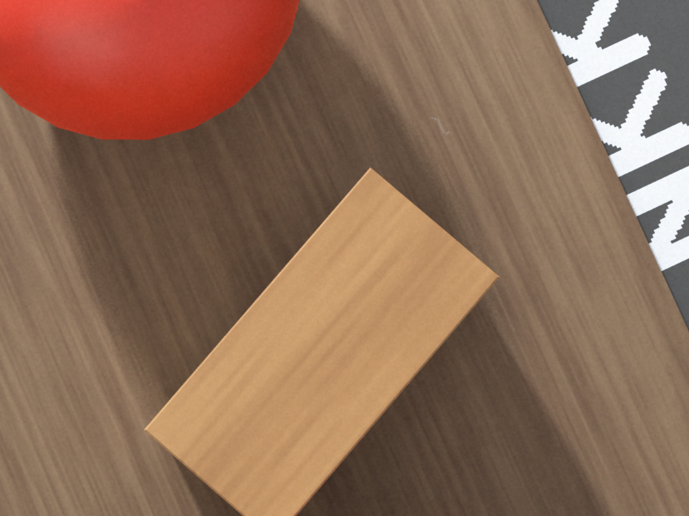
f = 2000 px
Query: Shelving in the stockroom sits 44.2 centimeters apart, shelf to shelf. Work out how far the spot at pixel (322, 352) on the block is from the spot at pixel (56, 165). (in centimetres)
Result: 8
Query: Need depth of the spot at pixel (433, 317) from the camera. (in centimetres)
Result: 35.2
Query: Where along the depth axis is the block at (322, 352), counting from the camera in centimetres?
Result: 35.1
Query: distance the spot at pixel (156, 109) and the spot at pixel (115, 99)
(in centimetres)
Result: 0.8
